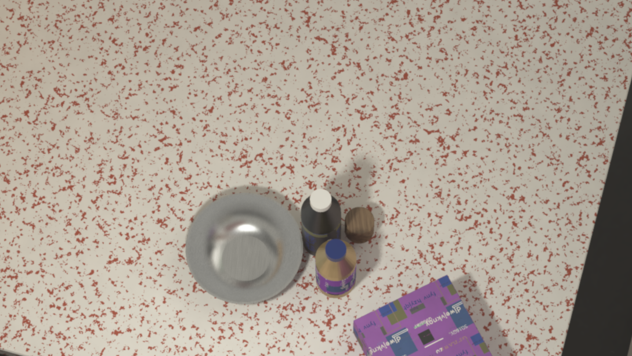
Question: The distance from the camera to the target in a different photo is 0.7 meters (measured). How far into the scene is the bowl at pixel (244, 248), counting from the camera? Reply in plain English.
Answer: Measured from the camera, the bowl at pixel (244, 248) is 2.94 meters away.

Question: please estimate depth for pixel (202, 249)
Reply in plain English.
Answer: In camera coordinates, pixel (202, 249) has a depth of 2.93 meters.

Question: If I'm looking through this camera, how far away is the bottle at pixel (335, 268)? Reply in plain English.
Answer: The camera sees the bottle at pixel (335, 268) at a depth of 2.82 meters.

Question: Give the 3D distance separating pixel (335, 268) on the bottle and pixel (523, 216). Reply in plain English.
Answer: The distance from pixel (335, 268) on the bottle to pixel (523, 216) is 0.32 meters.

